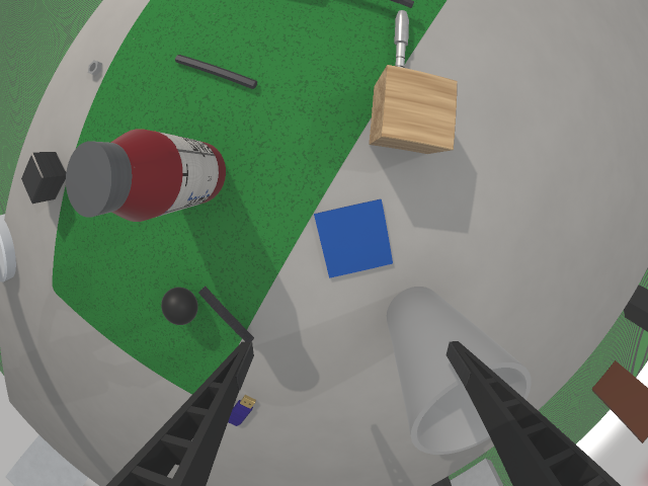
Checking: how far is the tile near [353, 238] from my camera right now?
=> 194 millimeters
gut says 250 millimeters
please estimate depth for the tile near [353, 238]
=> 194 millimeters
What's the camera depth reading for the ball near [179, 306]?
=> 181 millimeters
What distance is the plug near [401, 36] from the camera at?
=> 152 millimeters
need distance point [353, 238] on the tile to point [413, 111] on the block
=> 94 millimeters
